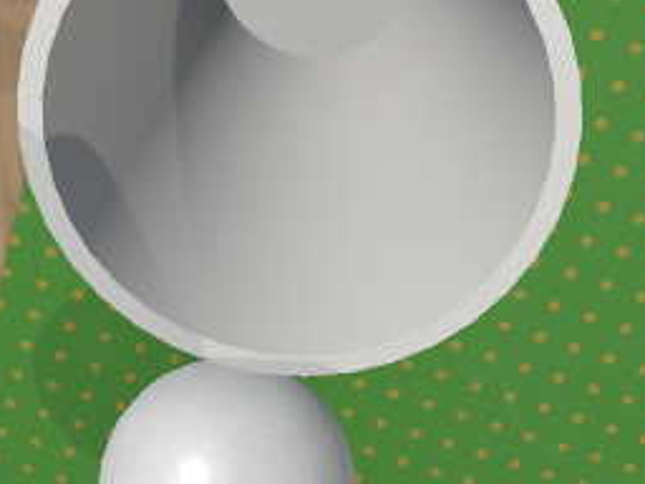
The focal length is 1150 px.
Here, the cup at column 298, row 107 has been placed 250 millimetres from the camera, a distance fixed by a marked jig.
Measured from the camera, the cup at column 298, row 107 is 250 millimetres away.
